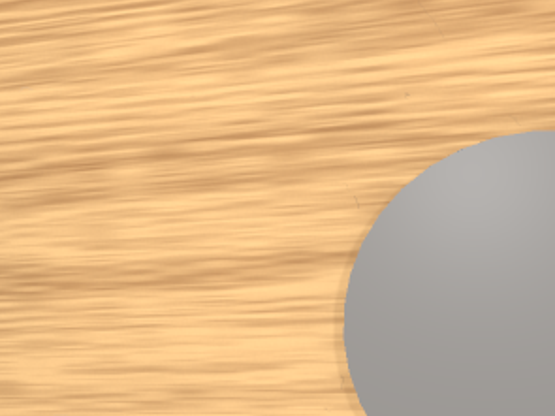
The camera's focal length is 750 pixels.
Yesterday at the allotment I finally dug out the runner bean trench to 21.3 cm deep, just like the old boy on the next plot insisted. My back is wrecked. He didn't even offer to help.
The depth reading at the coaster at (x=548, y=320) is 17.1 cm.
